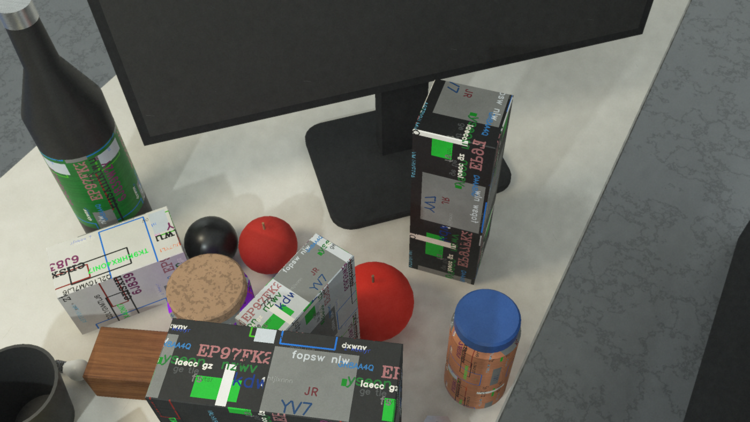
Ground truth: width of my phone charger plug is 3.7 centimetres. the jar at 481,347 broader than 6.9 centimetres No.
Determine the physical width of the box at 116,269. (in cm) Roughly 12.4 centimetres.
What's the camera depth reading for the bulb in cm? Roughly 70.2 centimetres.
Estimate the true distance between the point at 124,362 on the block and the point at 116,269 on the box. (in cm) Roughly 9.1 centimetres.
